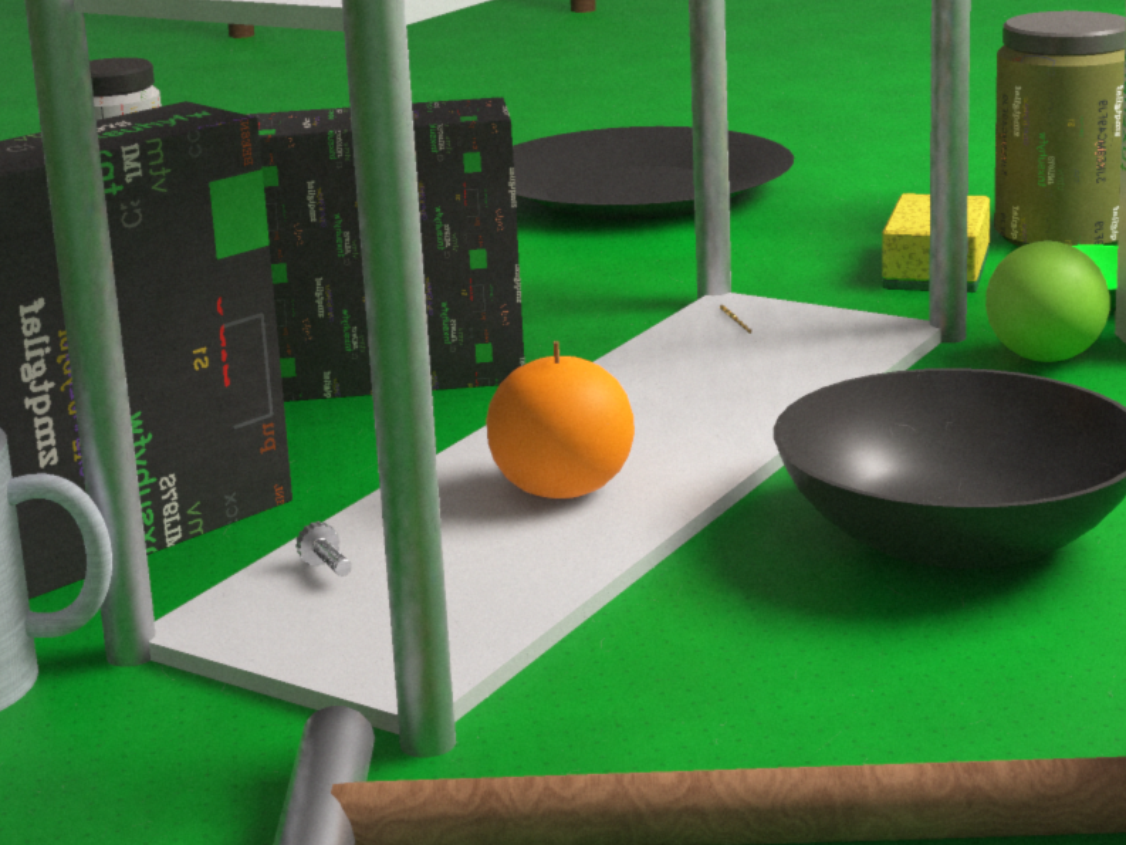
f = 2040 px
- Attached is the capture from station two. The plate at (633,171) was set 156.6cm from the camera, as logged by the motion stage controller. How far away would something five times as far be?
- 783cm
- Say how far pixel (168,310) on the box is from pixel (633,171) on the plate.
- ~68.9cm
